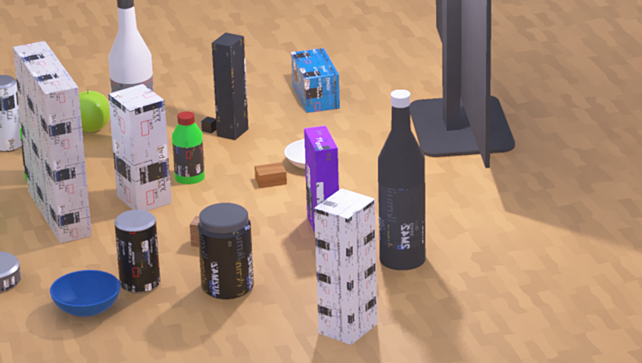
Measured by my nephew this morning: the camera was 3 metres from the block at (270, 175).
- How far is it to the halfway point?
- 1.5 metres.
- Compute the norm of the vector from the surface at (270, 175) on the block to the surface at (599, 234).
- 0.47 metres.
